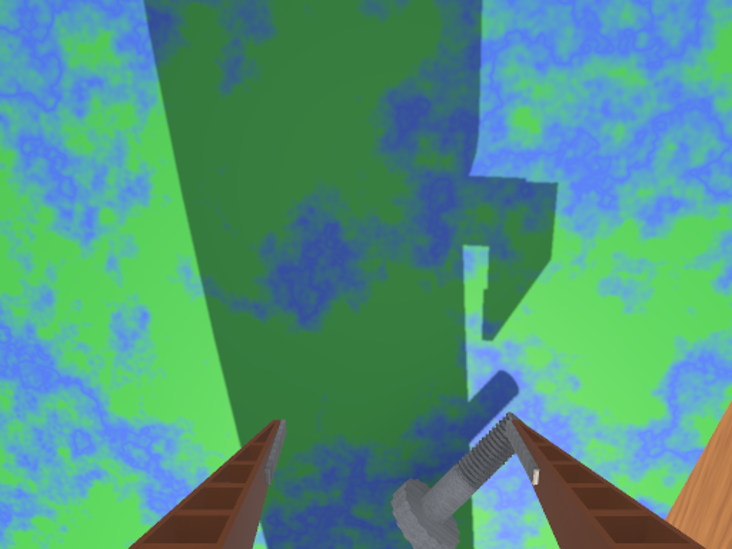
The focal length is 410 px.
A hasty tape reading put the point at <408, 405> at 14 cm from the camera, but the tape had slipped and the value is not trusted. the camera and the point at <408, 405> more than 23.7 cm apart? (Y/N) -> N.
